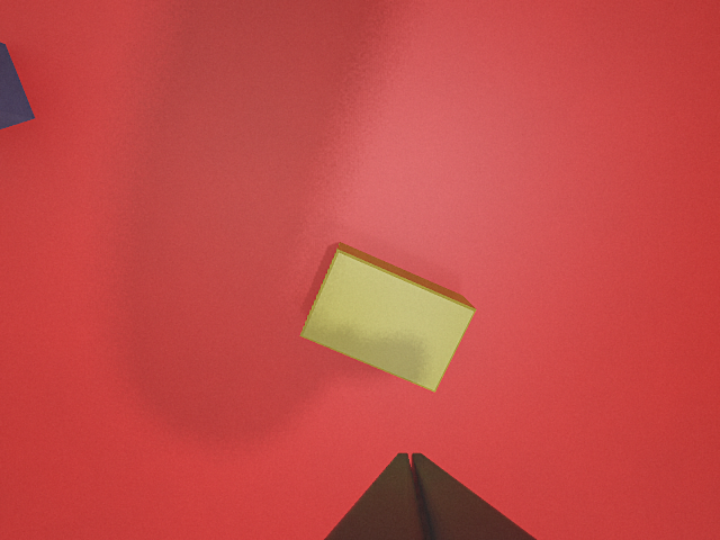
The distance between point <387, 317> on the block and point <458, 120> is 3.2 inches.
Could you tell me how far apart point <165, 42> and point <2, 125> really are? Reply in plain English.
Straight-line distance, point <165, 42> to point <2, 125>: 2.7 inches.

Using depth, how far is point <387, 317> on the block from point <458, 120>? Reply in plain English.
Measured point to point, point <387, 317> on the block and point <458, 120> are 3.2 inches apart.

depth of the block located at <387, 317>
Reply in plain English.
The depth of the block located at <387, 317> is 6.6 inches.

